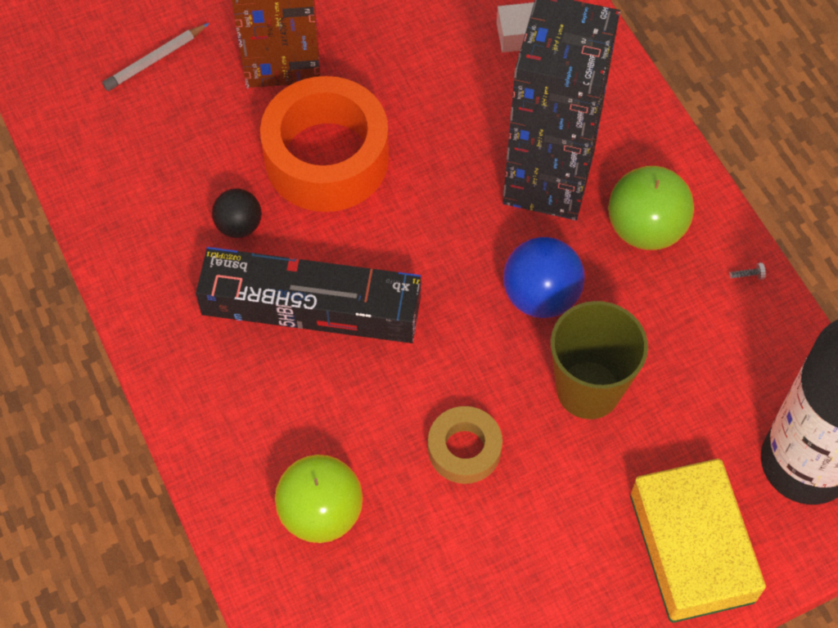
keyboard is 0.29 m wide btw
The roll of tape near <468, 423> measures 0.06 m across.
